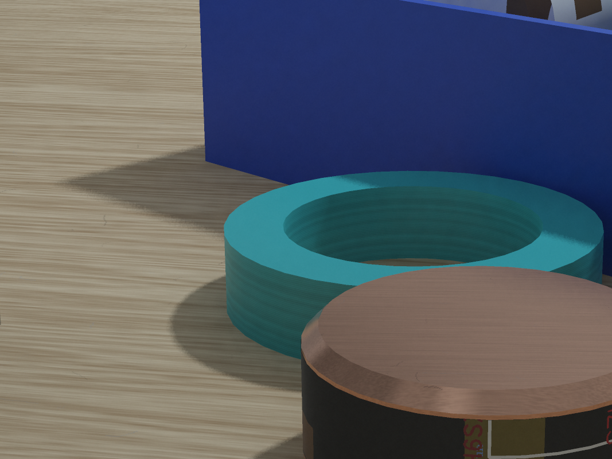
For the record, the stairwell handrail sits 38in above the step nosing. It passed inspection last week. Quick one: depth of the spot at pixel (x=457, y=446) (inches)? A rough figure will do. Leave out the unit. 13
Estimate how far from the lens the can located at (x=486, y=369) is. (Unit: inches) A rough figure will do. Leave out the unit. 14
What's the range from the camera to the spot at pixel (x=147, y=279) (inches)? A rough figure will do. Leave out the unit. 20
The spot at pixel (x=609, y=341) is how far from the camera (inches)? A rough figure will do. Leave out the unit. 14
